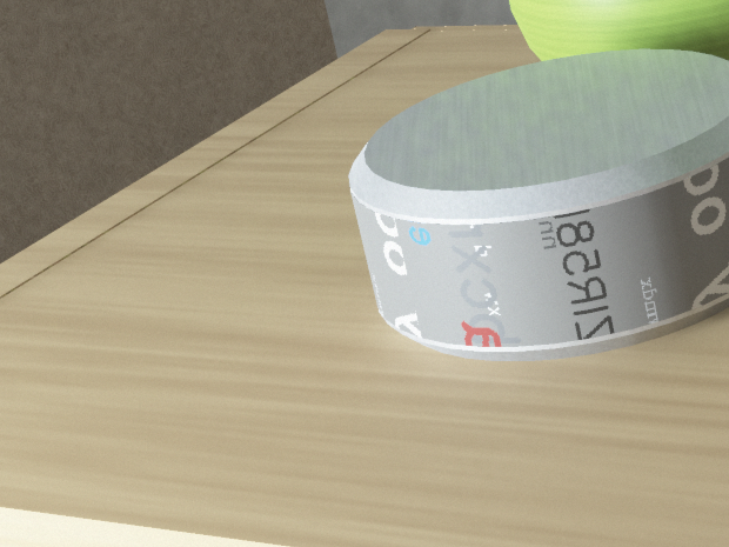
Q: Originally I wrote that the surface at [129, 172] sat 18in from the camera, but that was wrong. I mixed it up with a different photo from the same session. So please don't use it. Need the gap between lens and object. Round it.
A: 124in
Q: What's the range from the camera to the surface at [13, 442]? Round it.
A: 19in
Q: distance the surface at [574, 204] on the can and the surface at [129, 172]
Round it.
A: 107in
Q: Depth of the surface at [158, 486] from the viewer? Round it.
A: 18in
